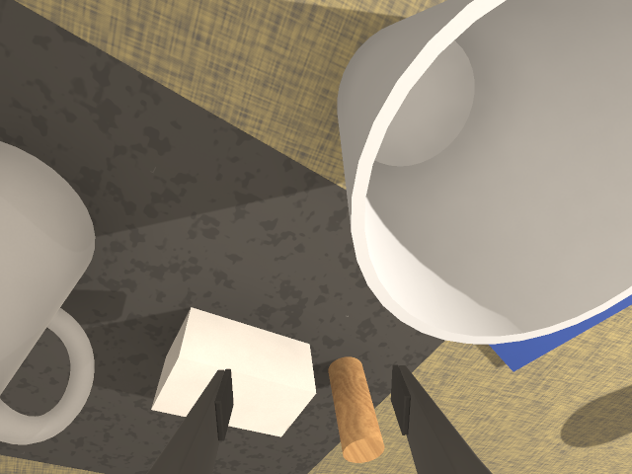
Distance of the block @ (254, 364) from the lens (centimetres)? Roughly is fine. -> 20 cm.
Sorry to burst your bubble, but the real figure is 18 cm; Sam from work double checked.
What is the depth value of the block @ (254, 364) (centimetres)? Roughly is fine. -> 18 cm.
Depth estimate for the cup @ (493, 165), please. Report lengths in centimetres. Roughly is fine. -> 14 cm.
